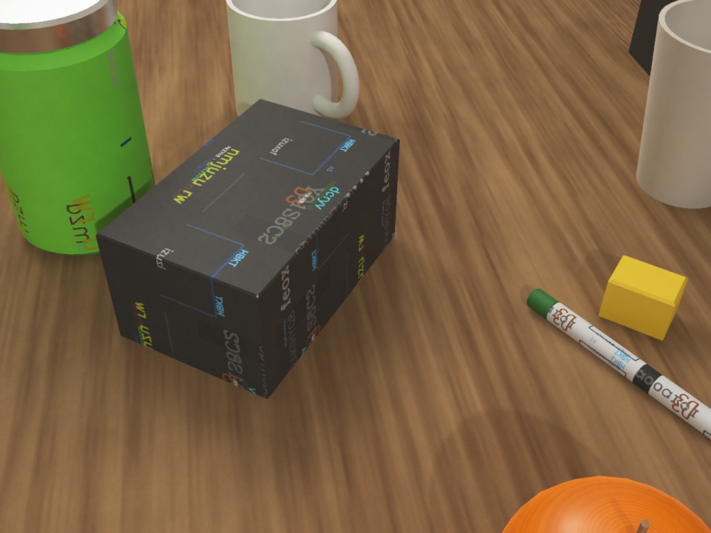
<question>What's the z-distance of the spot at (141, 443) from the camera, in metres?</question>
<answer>0.357 meters.</answer>
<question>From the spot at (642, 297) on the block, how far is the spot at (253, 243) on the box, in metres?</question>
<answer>0.184 meters.</answer>
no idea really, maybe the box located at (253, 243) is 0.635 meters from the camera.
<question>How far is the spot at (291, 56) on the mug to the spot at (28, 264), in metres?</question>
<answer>0.193 meters.</answer>
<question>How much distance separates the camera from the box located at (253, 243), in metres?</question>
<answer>0.358 meters.</answer>
